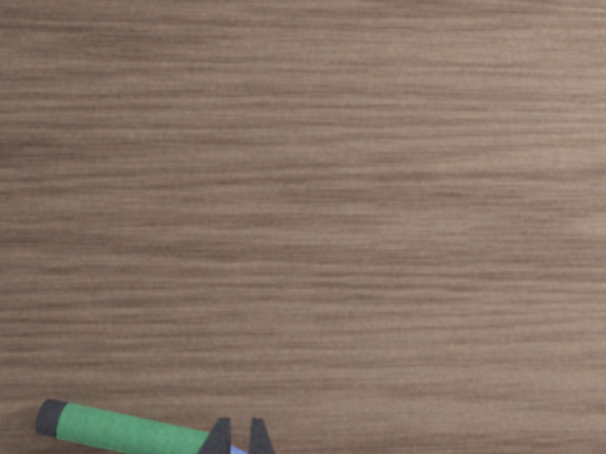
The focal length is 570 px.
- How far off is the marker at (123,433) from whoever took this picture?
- 28.6 centimeters.
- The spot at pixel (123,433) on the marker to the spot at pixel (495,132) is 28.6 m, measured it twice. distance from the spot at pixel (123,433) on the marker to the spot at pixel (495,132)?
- I think there's been a mix-up: it looks like 28.6 centimeters, not 28.6 m.
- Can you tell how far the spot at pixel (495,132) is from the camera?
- 37.6 centimeters.
